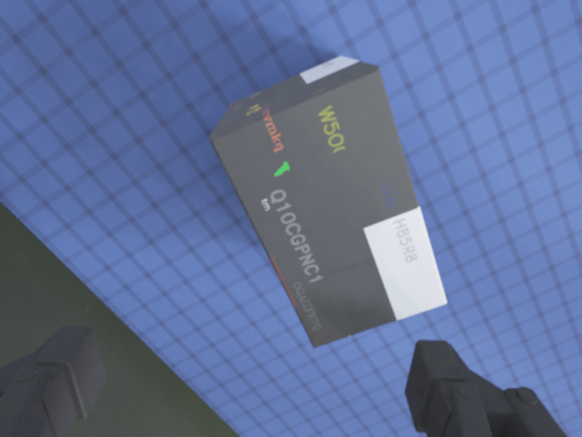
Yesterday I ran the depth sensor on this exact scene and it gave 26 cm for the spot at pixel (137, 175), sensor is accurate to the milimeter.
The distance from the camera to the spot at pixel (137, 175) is 26 cm.
